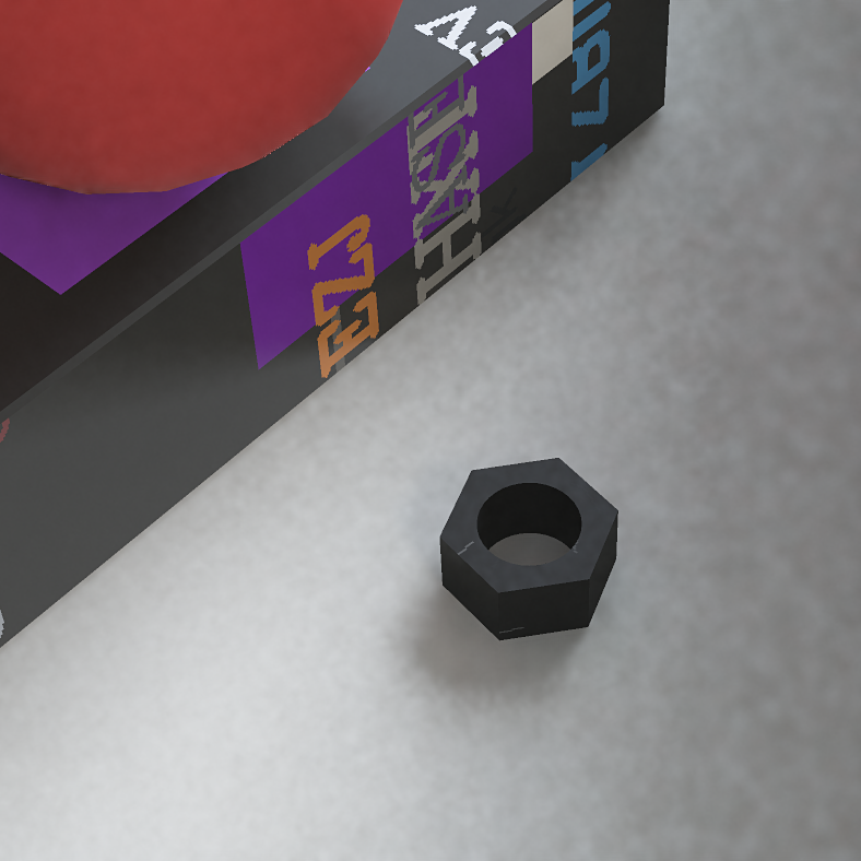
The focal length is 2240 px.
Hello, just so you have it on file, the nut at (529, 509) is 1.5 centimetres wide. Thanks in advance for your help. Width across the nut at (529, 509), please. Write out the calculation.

Physical size ~ 1.5 cm, as given
No estimate is needed, so the answer is 1.5 cm.
